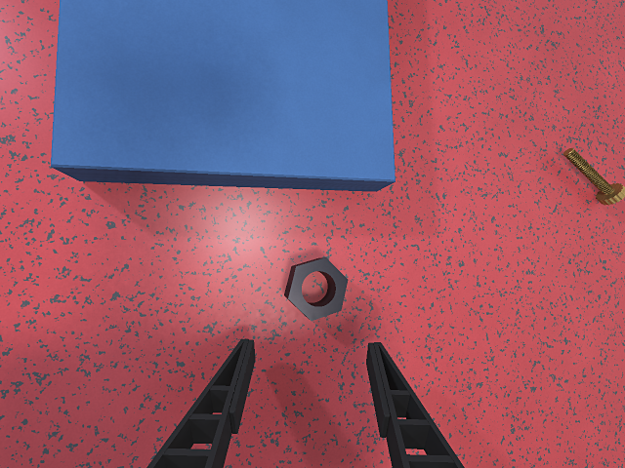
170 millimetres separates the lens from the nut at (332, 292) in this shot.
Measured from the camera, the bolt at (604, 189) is 226 millimetres away.
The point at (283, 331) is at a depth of 173 millimetres.
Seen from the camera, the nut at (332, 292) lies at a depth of 170 millimetres.
